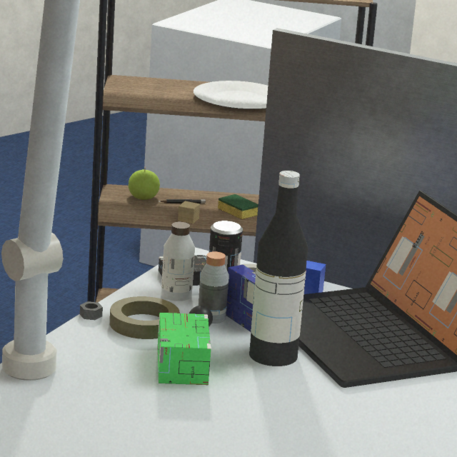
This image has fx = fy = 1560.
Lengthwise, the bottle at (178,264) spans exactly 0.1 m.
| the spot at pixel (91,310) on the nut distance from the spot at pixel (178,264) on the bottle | 0.13 m |
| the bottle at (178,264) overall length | 0.1 m |
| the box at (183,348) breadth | 0.06 m |
